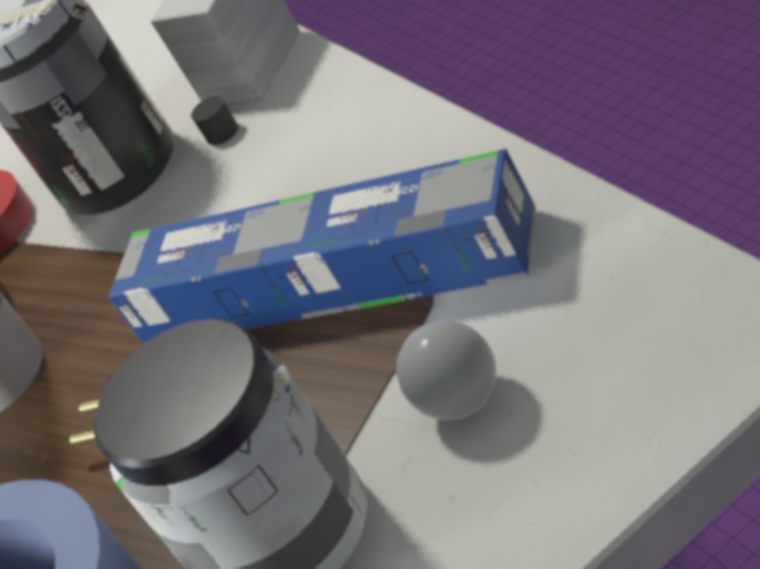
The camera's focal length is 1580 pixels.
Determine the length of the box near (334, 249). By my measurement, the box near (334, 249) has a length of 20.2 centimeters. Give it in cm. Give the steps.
Real size = 20.2 cm (as stated)
So the length is 20.2 cm.
